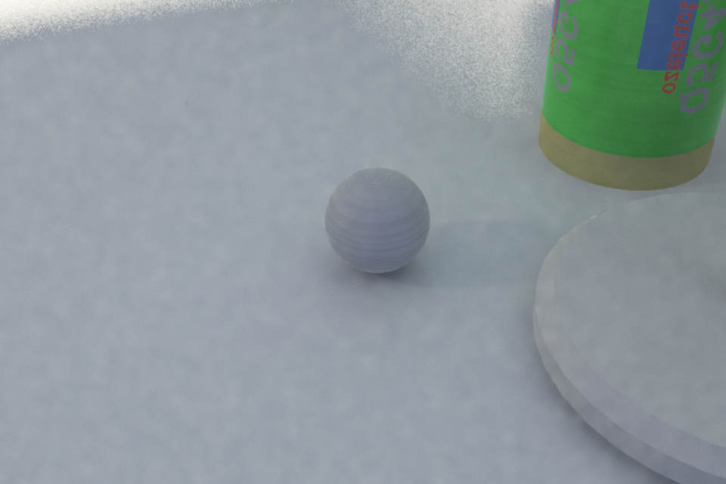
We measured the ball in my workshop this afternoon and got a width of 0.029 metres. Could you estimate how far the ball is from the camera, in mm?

219 mm

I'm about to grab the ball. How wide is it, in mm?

29 mm

